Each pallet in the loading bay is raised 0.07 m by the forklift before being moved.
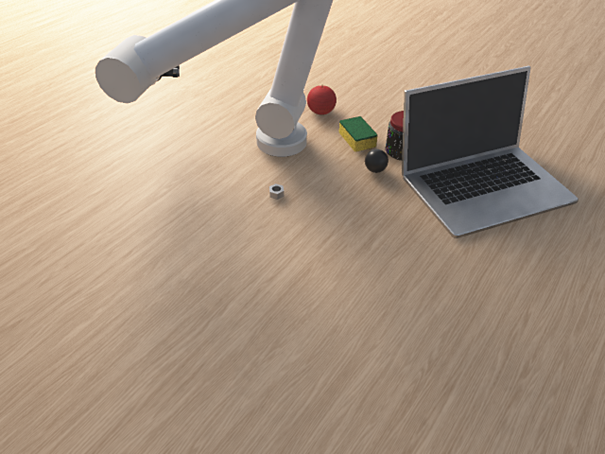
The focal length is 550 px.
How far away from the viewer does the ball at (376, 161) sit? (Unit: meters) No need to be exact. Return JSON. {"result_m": 1.29}
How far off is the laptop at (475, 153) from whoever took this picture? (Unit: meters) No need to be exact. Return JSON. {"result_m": 1.35}
